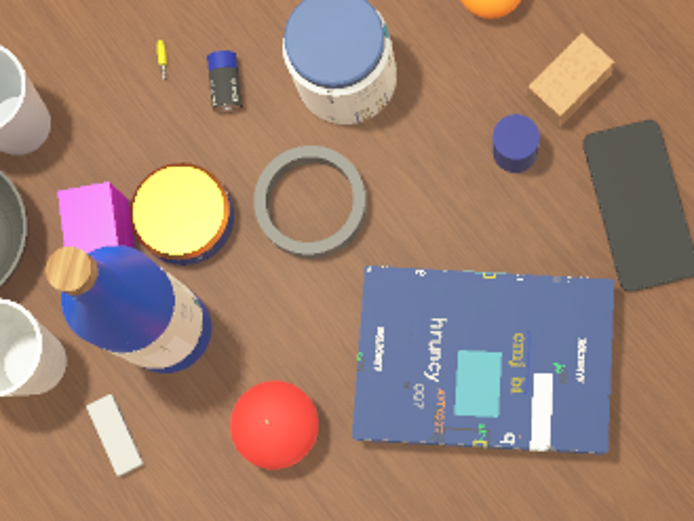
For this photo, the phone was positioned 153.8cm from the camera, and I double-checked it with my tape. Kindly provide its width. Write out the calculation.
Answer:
Depth ≈ 153.8 cm (from the question)
Edges: (601, 216), (678, 195)
Size in the image = √((678 − 601)² + (216 − 195)²) = 80 px
Focal length ≈ 1440 px
Actual size = depth × size in the image / focal length = 153.8 × 80 / 1440 = 8.5 cm
